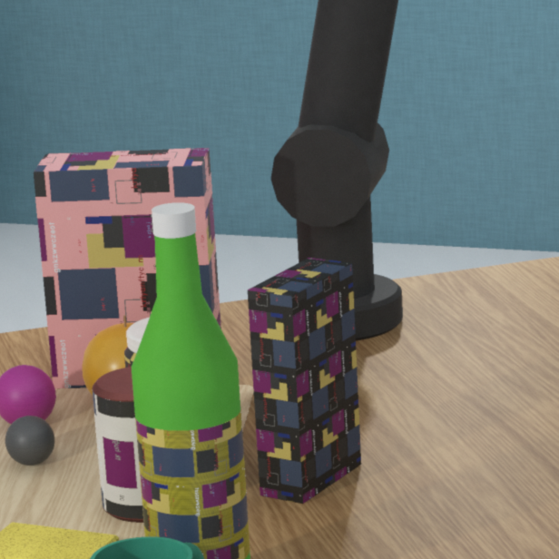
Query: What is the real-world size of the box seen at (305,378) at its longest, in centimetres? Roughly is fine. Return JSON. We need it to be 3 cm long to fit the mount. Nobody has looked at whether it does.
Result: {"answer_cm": 19}
